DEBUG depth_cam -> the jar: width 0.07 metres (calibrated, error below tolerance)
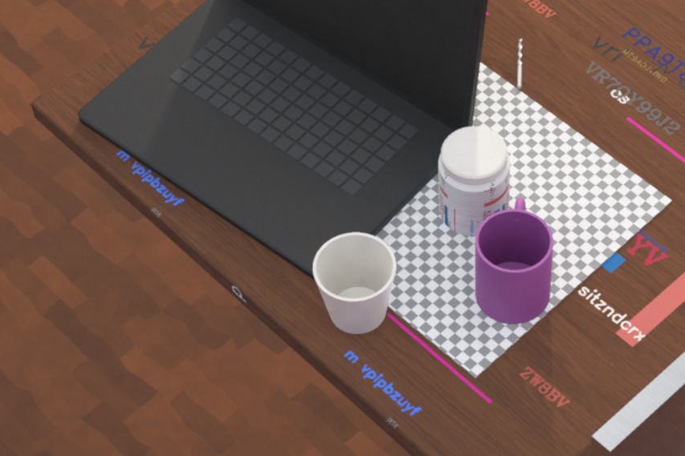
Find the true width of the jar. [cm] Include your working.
Physical size ≈ 7.0 cm (from the question)
There's nothing to calculate: the width is 7.0 cm.
